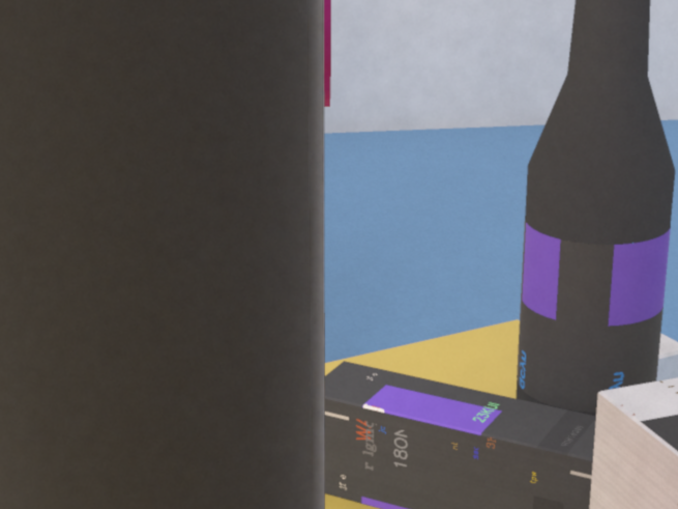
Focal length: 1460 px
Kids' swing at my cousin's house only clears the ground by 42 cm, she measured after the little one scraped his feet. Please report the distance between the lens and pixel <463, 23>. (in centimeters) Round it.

390

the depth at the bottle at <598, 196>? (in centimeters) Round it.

59

